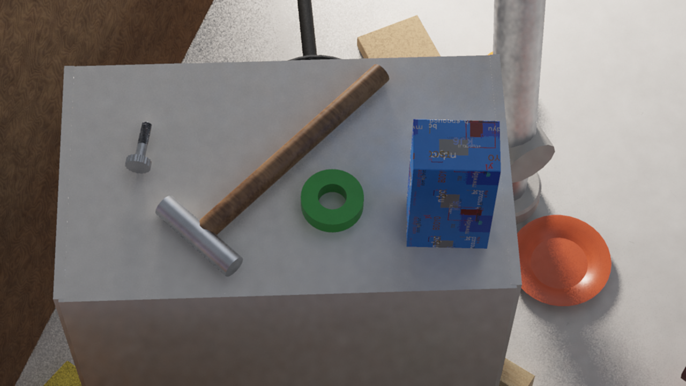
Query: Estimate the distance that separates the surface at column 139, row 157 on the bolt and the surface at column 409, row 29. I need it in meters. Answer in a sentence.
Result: The 3D distance between the surface at column 139, row 157 on the bolt and the surface at column 409, row 29 comes to 0.89 m.
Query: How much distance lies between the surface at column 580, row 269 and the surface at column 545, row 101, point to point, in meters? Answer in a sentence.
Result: Measured point to point, the surface at column 580, row 269 and the surface at column 545, row 101 are 0.29 m apart.
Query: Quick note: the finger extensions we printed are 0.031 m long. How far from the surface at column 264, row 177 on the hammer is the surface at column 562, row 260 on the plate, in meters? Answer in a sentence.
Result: The segment joining the surface at column 562, row 260 on the plate and the surface at column 264, row 177 on the hammer has a length of 0.76 m.
